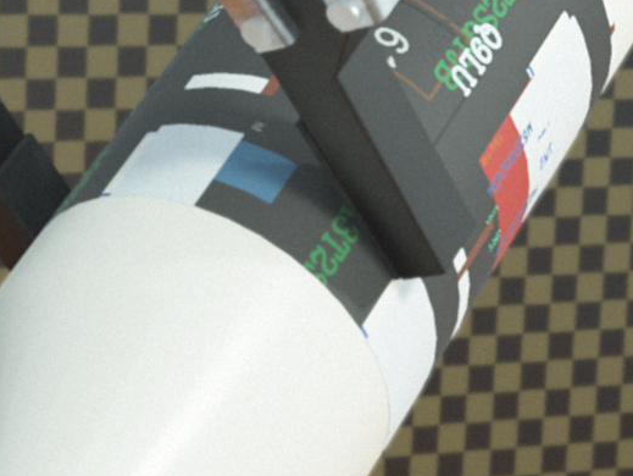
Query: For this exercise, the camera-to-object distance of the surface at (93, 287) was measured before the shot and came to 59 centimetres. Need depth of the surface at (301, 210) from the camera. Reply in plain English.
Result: 60.5 centimetres from the camera.
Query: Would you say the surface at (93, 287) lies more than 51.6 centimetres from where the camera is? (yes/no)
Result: Yes.
